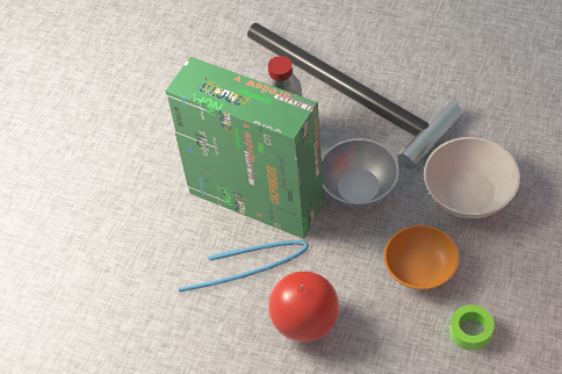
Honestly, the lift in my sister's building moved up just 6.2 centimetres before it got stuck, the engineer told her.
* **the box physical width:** 19 centimetres
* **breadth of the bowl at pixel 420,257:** 9 centimetres
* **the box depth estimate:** 130 centimetres
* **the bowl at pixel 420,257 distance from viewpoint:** 139 centimetres
